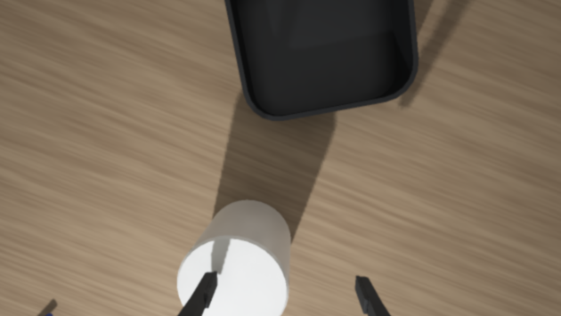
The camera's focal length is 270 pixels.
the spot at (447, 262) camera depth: 0.191 m
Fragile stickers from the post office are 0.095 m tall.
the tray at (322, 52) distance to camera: 0.167 m
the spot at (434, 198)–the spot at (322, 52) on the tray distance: 0.123 m
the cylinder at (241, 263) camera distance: 0.138 m
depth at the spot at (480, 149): 0.176 m
